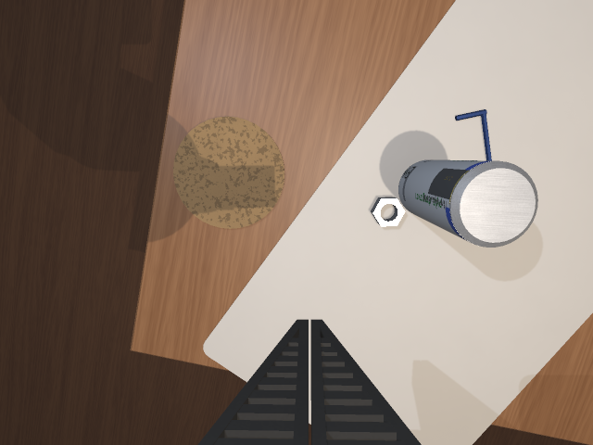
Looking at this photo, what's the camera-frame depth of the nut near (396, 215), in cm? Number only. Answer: 35.5
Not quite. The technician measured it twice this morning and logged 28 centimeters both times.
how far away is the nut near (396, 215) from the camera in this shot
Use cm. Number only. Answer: 28
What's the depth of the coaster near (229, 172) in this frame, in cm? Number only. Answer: 28.2
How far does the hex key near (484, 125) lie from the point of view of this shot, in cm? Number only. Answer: 27.3
